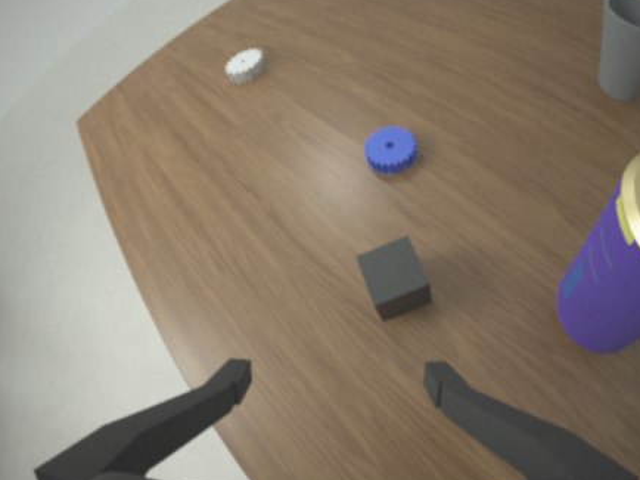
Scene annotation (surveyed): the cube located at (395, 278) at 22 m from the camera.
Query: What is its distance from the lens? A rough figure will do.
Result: I think there's been a mix-up: it looks like 22 cm, not 22 m.
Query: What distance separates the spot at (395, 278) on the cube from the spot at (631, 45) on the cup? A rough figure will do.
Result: 27 cm.
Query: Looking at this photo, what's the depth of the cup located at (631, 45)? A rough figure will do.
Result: 21 cm.
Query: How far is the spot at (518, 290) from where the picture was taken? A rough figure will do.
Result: 23 cm.
